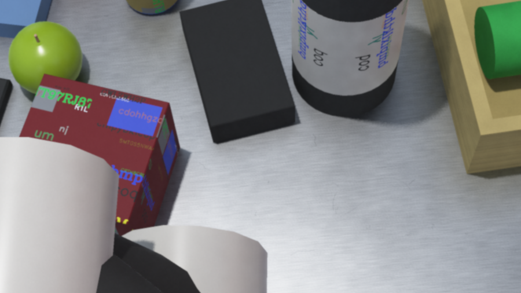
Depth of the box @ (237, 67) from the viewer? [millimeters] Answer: 894 mm
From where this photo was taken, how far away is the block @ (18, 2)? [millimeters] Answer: 957 mm
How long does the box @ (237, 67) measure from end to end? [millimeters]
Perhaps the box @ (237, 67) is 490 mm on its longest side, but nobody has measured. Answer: 120 mm
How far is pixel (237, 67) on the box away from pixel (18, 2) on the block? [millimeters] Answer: 211 mm
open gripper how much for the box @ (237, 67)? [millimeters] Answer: 73 mm
